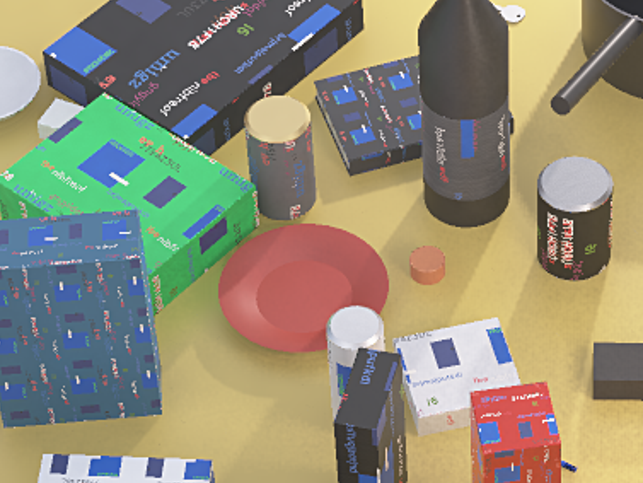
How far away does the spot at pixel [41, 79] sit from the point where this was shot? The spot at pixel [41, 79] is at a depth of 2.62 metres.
2.62 metres
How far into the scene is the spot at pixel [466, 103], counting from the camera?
2.36 metres
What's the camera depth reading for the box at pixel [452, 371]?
2.34 metres
